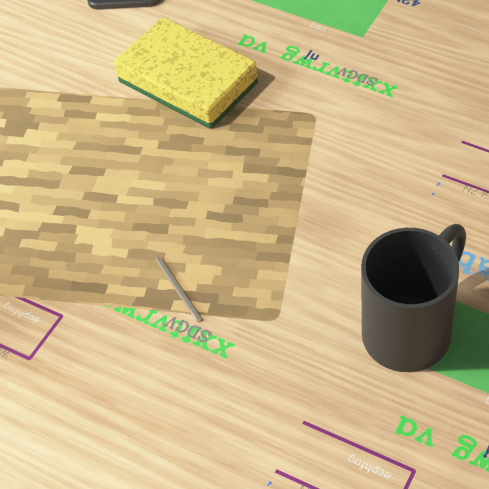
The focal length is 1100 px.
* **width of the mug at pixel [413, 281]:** 66mm
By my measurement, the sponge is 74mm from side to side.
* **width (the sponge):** 74mm
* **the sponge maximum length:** 111mm
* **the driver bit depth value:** 848mm
